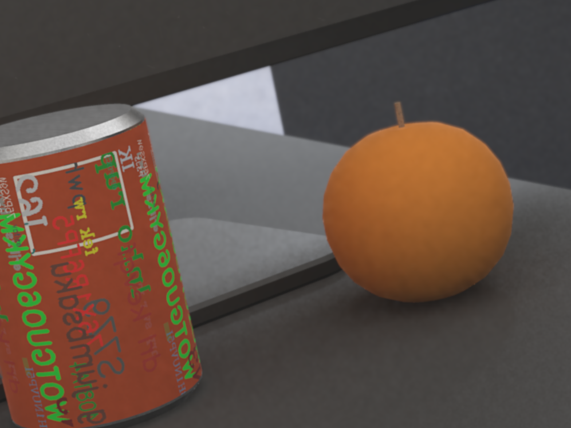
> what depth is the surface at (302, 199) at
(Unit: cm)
92.1 centimetres
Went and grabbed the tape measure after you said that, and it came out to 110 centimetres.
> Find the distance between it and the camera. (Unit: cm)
110 centimetres
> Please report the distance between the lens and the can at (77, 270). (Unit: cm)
70 centimetres
